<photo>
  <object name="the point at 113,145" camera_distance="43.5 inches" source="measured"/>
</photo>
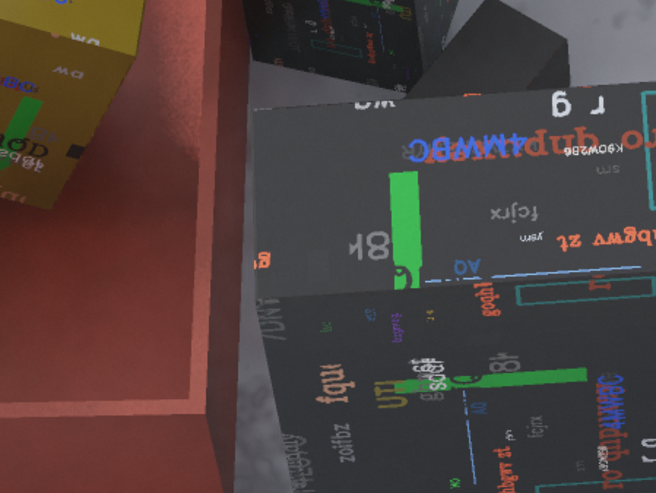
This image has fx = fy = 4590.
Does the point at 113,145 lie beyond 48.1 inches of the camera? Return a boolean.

false

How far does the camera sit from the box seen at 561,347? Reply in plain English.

That's 36.4 inches.

